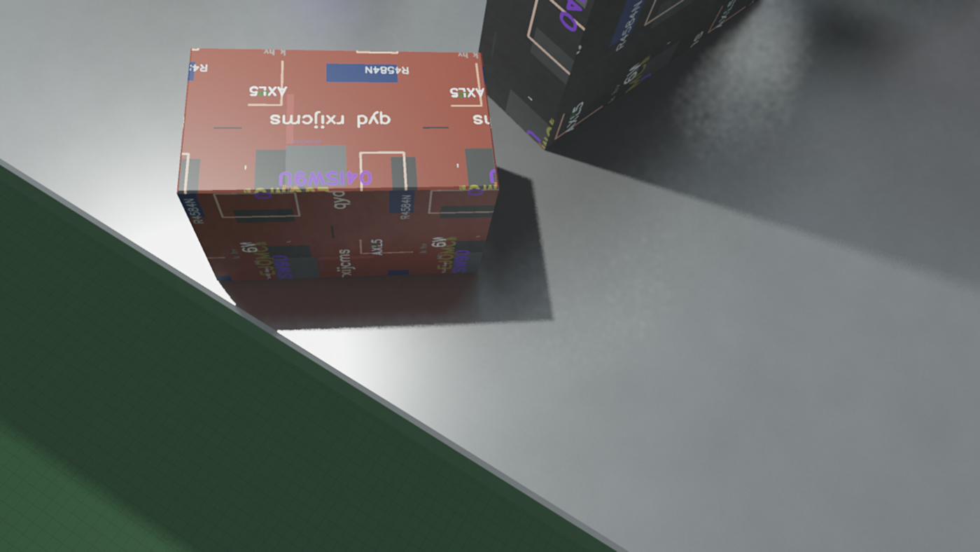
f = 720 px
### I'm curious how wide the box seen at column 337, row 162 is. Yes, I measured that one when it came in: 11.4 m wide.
About 11.4 centimeters, going by the photo. Is 11.4 m a typo?

